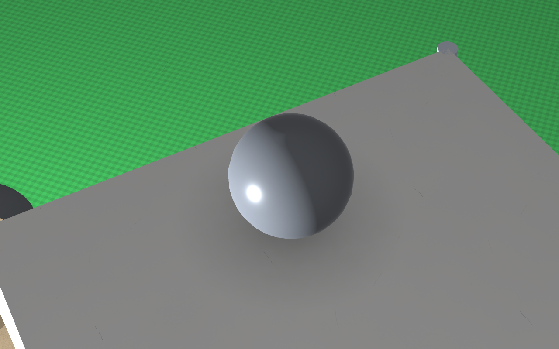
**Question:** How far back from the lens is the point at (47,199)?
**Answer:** 48.3 inches

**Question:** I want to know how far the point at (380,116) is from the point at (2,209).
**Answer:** 31 inches

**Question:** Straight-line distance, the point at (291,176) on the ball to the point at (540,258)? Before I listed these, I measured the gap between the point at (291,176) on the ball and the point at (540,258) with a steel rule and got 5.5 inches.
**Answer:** 5.5 inches

